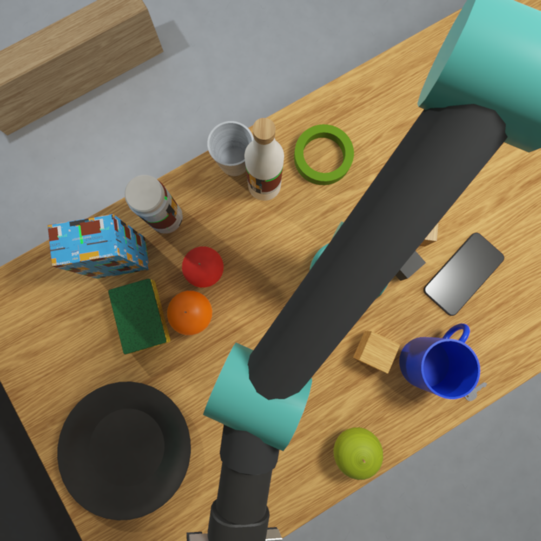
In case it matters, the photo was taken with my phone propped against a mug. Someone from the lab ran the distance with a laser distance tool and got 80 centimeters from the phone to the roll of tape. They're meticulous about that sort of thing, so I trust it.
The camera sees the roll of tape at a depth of 80 centimeters.
